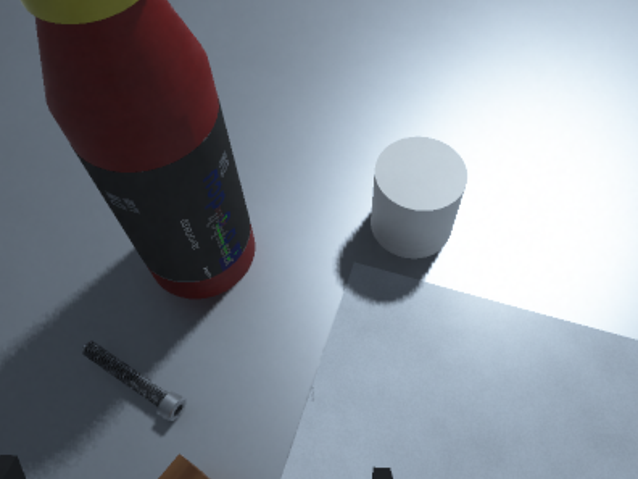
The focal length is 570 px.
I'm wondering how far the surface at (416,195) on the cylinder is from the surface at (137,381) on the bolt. 11.9 centimeters
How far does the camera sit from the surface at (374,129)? 26.7 centimeters
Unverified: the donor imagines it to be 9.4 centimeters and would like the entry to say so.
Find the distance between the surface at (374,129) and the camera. 26.7 centimeters
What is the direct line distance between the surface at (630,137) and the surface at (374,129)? 11.8 centimeters
